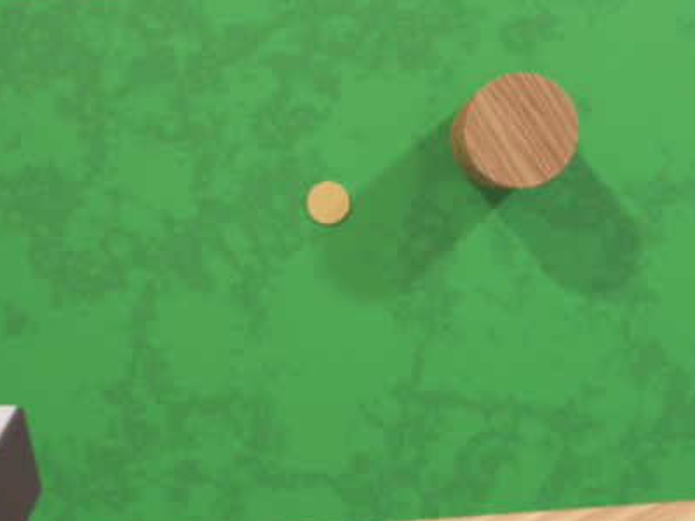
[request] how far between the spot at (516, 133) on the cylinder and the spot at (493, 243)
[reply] 8 cm.
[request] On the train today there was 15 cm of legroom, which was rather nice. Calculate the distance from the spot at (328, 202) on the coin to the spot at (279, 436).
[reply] 11.7 cm.
